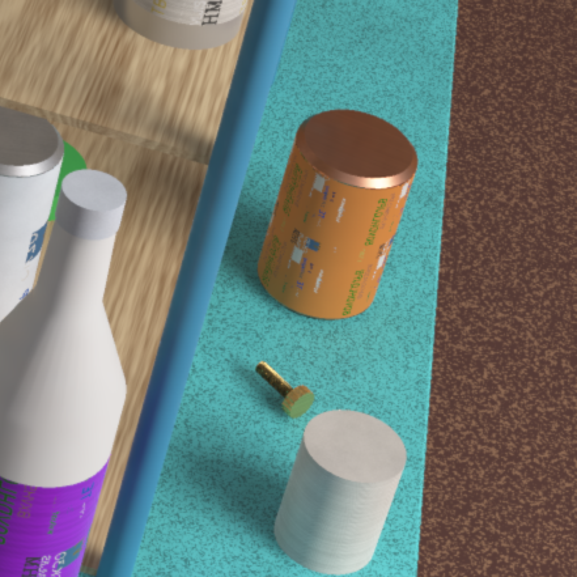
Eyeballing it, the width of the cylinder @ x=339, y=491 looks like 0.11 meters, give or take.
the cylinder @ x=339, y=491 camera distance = 1.59 meters.
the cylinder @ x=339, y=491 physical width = 0.06 meters.
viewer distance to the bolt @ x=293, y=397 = 1.71 meters.
